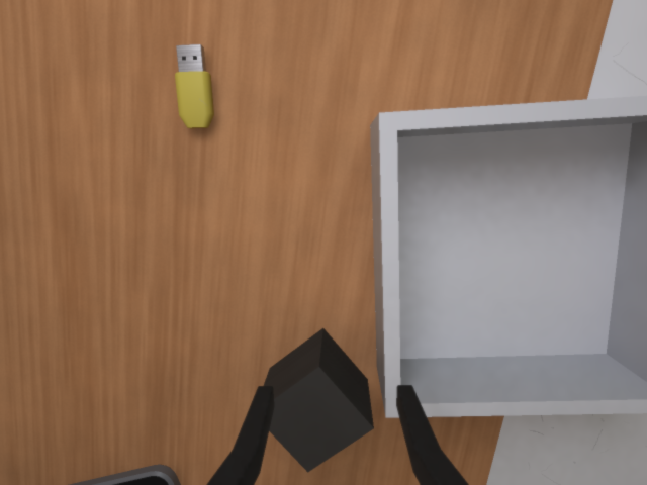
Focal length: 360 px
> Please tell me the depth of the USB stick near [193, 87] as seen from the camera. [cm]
17.2 centimetres.
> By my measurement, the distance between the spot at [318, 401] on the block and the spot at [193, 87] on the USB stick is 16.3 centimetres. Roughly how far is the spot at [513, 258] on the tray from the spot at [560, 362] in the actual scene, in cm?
6.2 centimetres.
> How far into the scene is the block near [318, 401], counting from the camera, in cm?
17.1 centimetres.
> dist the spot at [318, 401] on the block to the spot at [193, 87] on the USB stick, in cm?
16.3 centimetres.
